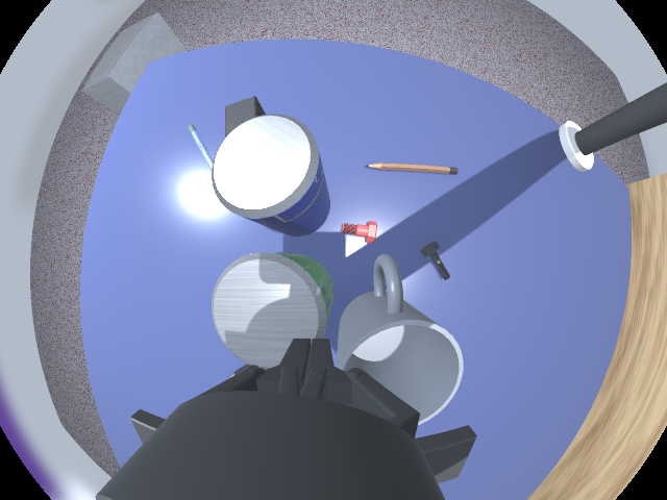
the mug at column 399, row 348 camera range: 227 millimeters
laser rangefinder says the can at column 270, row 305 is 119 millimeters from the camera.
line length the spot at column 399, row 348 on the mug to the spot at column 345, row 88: 290 millimeters
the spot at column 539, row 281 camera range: 209 millimeters
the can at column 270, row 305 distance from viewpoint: 119 millimeters
